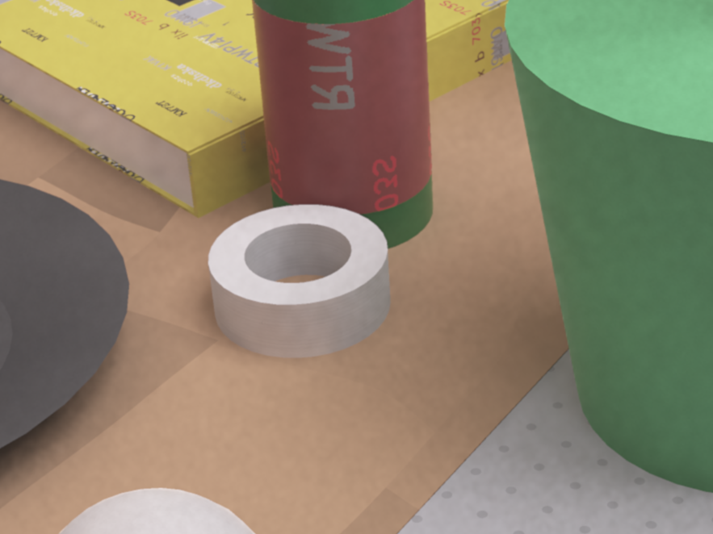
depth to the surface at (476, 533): 17.5 inches
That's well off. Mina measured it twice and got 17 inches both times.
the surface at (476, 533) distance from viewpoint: 17 inches
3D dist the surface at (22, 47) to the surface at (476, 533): 10.7 inches
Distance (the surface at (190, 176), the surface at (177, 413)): 4 inches
